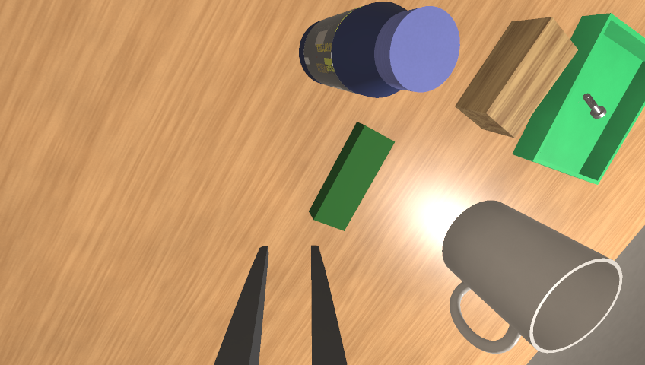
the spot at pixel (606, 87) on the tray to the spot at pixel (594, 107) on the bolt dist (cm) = 3
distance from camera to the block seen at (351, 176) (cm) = 25
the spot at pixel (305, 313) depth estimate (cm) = 31
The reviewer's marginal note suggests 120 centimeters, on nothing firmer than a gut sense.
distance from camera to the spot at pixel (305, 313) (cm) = 31
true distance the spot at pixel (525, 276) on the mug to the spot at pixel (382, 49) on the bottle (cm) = 22
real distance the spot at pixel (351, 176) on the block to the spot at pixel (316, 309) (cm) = 15
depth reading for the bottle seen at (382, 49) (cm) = 12
